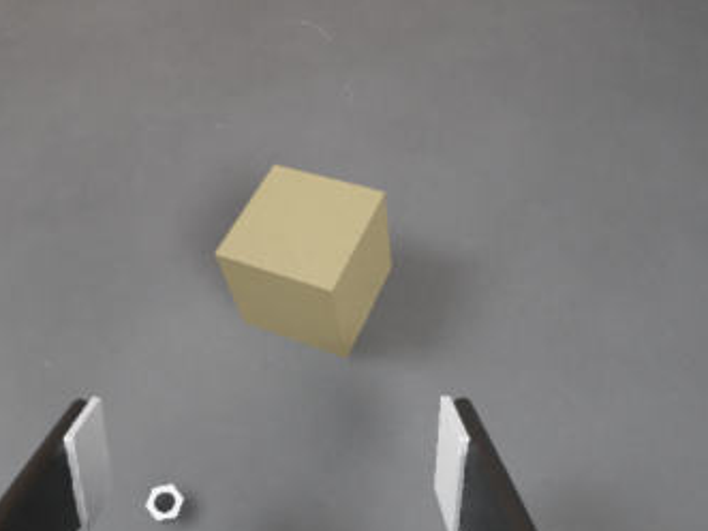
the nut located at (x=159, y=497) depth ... 18.1 centimeters.
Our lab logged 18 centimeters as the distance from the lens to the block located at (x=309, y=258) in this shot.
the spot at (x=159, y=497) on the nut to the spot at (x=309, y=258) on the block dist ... 8 centimeters.
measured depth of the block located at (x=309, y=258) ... 18 centimeters.
